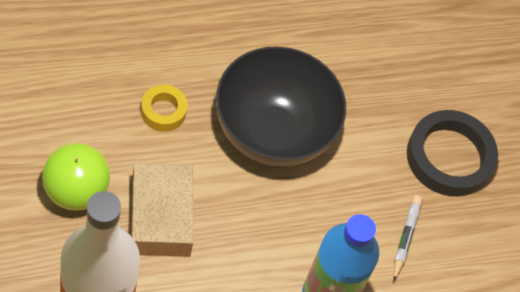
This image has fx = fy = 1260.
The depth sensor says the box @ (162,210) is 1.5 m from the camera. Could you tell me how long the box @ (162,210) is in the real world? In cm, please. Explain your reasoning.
Distance = 150.0 cm (as stated)
Edge pixels: (161, 256), (163, 165)
Size in the image = √((163 - 161)² + (256 - 165)²) = 91 px
Real size = distance × size in the image / focal length = 150.0 × 91 / 1260 = 10.8 cm
